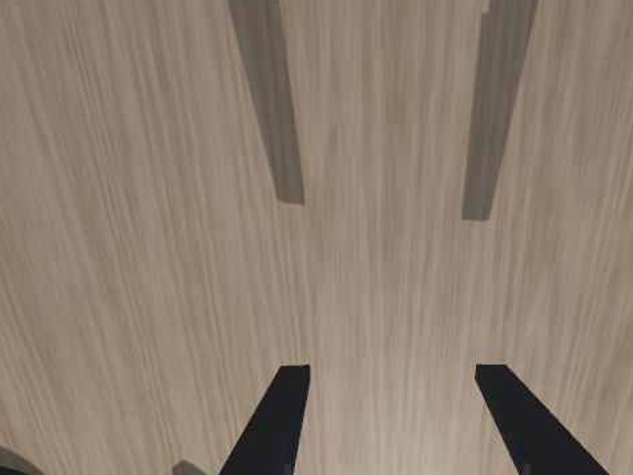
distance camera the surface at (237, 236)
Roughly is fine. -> Around 14 cm.
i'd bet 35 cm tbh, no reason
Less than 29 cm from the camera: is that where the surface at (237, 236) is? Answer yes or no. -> yes
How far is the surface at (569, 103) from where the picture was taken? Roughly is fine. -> 11 cm, roughly.
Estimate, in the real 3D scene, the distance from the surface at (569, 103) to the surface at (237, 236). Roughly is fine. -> 12 cm or so.
